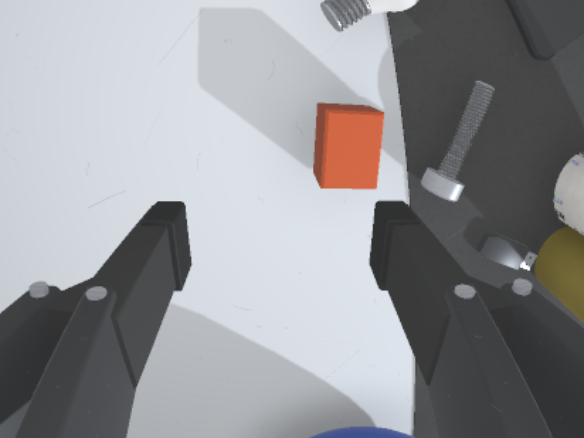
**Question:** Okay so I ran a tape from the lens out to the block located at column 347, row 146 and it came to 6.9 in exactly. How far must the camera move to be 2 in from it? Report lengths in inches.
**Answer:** 4.9 in.

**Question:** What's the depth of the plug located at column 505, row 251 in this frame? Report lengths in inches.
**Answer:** 9.1 in.

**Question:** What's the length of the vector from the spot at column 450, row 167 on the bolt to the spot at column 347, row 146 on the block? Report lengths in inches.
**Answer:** 2.4 in.

